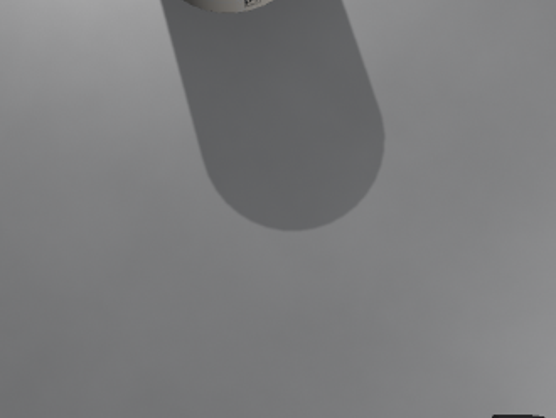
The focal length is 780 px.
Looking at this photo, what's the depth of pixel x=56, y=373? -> 34 centimeters
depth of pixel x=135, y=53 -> 33.7 centimeters
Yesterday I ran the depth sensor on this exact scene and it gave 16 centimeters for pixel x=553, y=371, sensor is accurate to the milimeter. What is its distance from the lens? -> 16 centimeters
